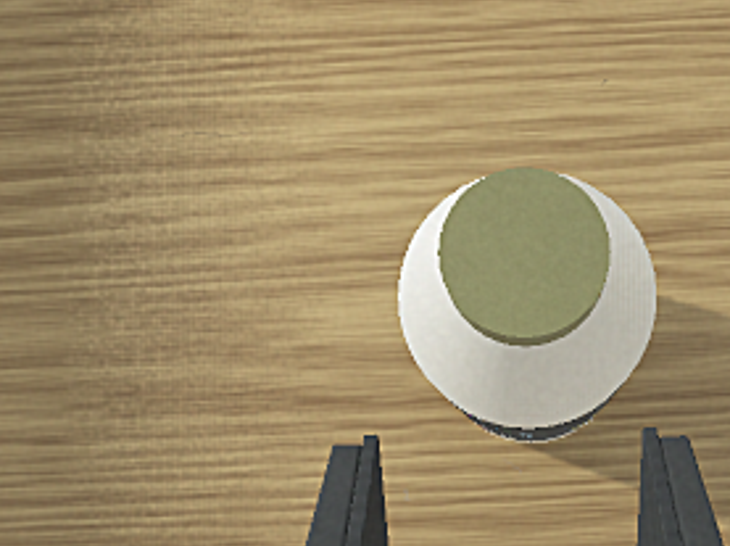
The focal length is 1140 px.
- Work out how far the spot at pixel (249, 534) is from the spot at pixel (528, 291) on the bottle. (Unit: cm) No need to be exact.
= 18
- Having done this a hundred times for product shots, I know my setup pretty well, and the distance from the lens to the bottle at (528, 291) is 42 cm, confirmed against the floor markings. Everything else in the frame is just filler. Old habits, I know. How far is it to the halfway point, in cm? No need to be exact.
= 21
